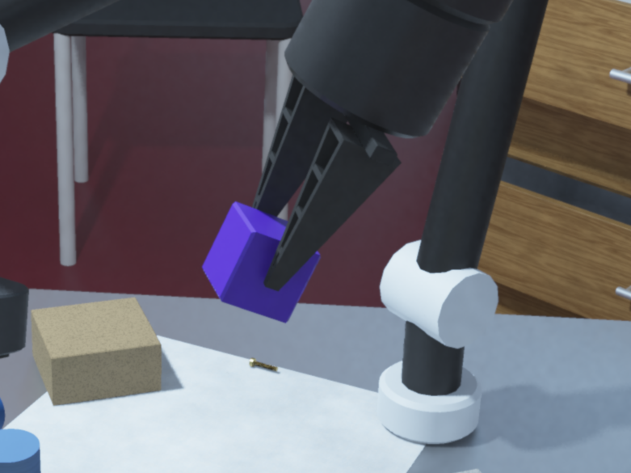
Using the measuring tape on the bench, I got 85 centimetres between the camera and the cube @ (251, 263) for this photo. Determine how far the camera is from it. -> 85 centimetres
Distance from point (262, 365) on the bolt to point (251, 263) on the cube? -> 86.3 centimetres
